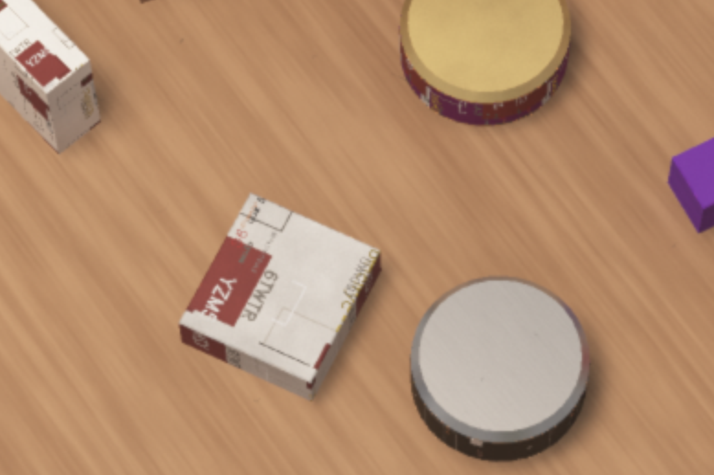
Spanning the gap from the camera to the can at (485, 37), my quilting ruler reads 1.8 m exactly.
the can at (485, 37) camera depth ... 1.8 m
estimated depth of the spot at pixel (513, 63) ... 1.8 m
